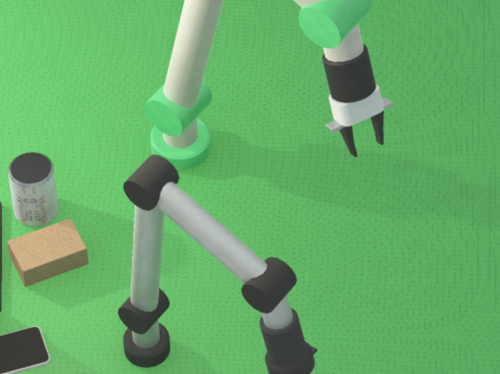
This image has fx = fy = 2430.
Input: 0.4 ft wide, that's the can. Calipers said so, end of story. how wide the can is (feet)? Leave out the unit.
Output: 0.4
